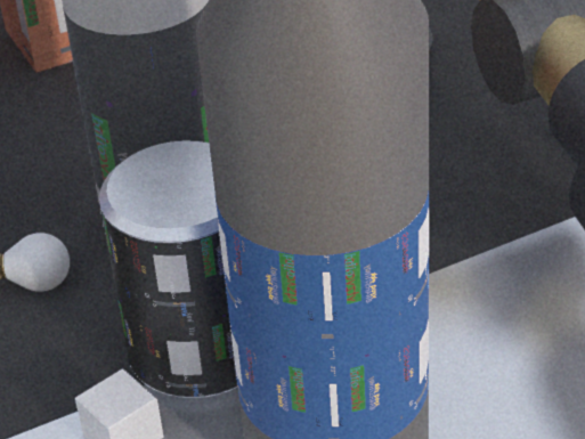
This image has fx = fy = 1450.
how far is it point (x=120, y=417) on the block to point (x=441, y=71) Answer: 364 millimetres
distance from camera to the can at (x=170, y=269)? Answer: 662 millimetres
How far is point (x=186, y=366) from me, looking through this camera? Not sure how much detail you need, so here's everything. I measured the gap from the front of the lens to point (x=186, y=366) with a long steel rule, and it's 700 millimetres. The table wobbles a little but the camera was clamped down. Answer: 700 millimetres
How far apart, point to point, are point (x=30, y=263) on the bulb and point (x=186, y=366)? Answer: 121 millimetres
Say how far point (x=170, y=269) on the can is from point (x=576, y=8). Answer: 266 millimetres
